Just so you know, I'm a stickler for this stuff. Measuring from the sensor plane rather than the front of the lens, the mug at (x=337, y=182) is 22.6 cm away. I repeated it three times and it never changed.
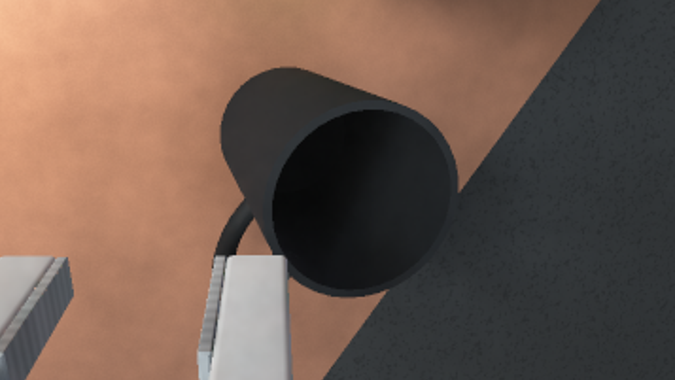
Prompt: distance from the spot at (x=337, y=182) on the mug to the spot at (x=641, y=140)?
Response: 18.1 cm

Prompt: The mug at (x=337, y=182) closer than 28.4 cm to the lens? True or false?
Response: true

